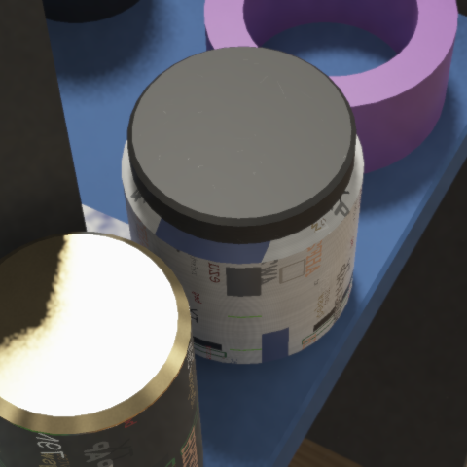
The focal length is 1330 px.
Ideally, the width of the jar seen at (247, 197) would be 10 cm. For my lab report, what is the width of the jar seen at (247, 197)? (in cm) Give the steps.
Distance from the camera ≈ 48.4 cm
Opposite edges: (125, 204), (359, 204)
Size in the image = 359 − 125 = 234 px
True size = distance from the camera × size in the image / focal length = 48.4 × 234 / 1330 = 8.5 cm
